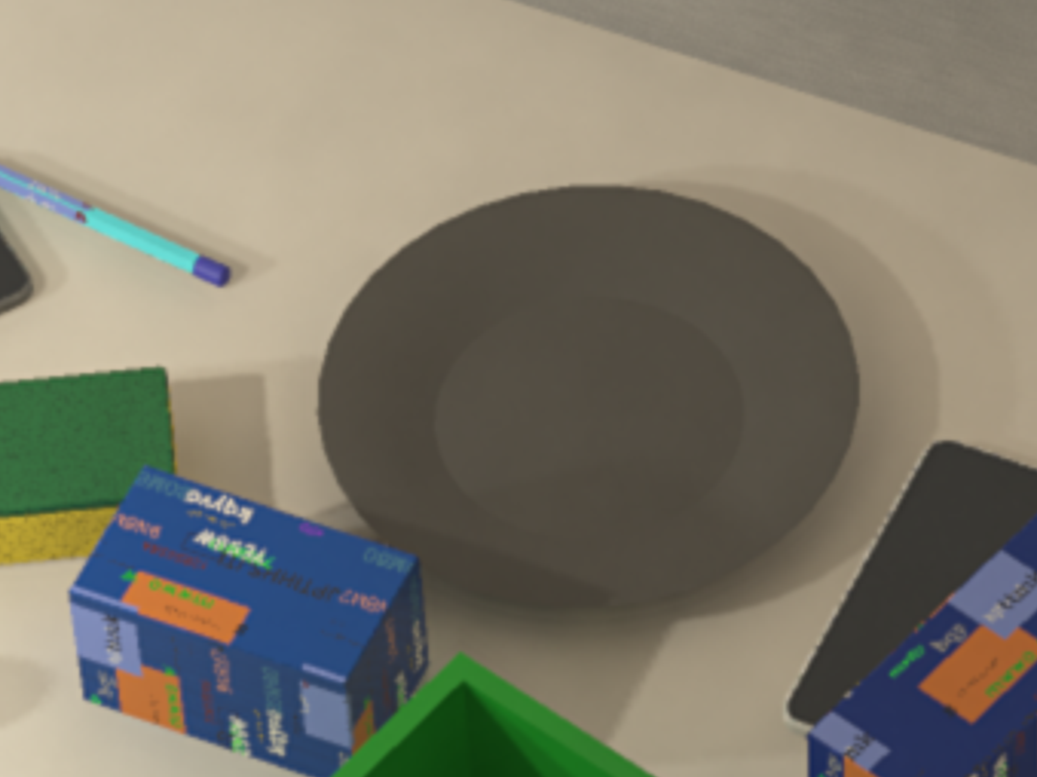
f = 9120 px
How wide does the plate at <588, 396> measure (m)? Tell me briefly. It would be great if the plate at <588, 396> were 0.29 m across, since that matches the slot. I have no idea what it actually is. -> The plate at <588, 396> has a width of 0.22 m.
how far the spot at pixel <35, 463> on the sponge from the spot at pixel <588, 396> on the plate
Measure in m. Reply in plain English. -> Straight-line distance, the spot at pixel <35, 463> on the sponge to the spot at pixel <588, 396> on the plate: 0.24 m.
